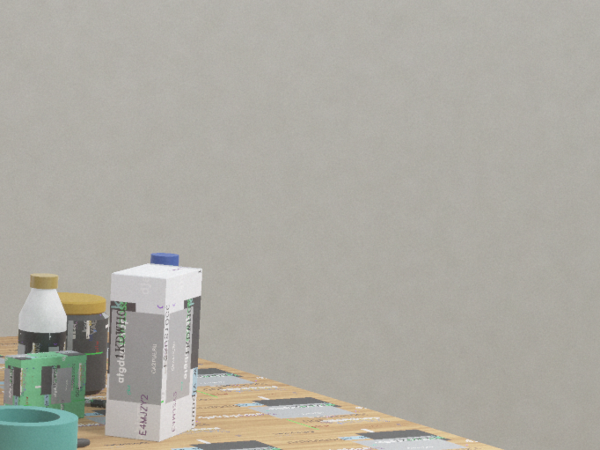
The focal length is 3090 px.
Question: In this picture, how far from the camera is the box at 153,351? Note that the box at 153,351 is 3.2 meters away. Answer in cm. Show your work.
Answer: Depth = 320.0 cm (your figure)
So the depth is 320.0 cm.
